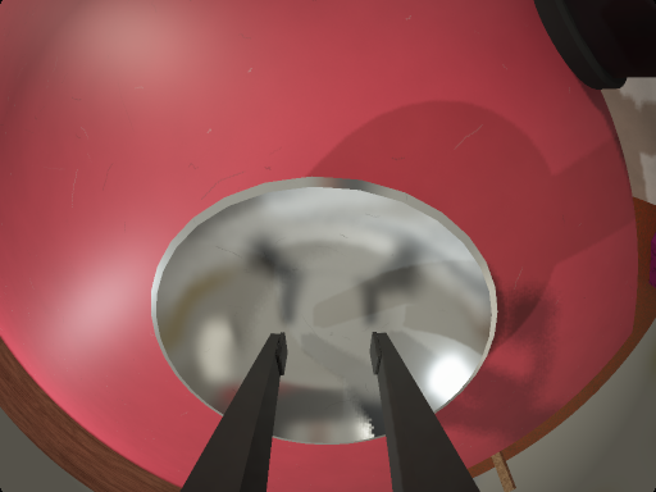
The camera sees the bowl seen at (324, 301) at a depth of 0.123 m.
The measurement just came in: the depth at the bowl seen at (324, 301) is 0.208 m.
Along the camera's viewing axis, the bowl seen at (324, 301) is 0.208 m out.
